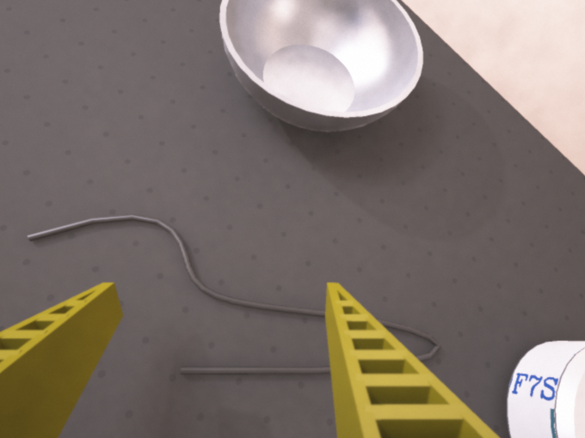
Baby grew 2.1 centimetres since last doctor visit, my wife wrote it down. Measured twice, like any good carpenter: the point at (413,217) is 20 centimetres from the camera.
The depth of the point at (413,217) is 20 centimetres.
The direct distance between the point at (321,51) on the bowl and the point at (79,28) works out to 15 centimetres.
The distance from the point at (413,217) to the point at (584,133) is 44 centimetres.
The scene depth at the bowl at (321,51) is 23 centimetres.
